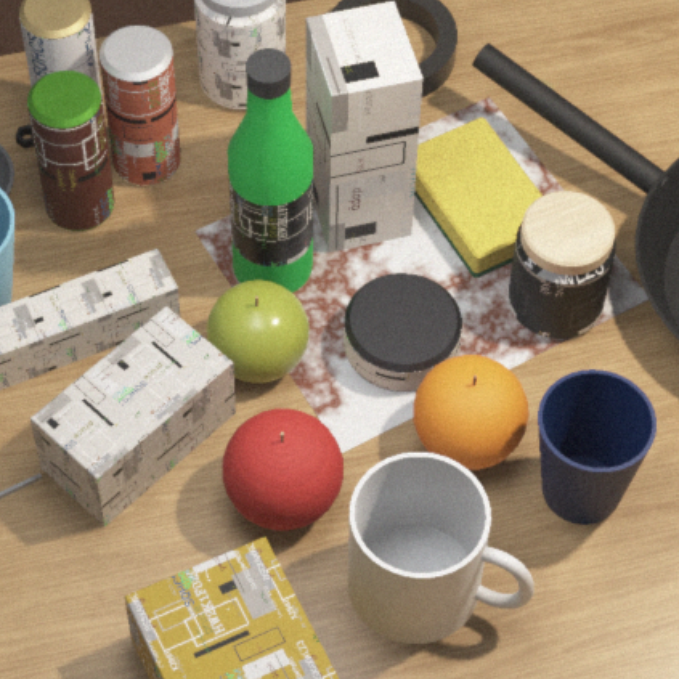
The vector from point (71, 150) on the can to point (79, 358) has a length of 0.15 meters.
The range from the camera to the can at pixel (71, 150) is 1.5 meters.
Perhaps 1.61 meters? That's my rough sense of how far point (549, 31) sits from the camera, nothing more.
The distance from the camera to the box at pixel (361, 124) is 1.46 meters.
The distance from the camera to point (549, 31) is 1.7 meters.
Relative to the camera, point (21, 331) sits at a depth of 1.49 meters.
